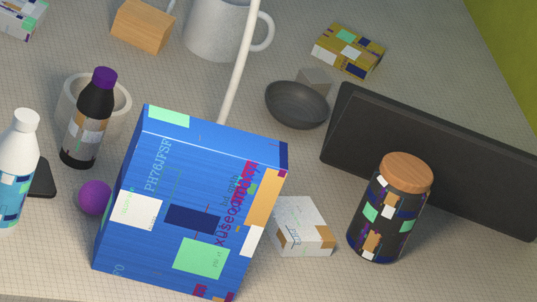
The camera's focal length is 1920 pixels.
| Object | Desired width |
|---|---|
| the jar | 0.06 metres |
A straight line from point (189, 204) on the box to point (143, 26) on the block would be 0.52 metres long.
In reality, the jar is 0.07 metres wide.
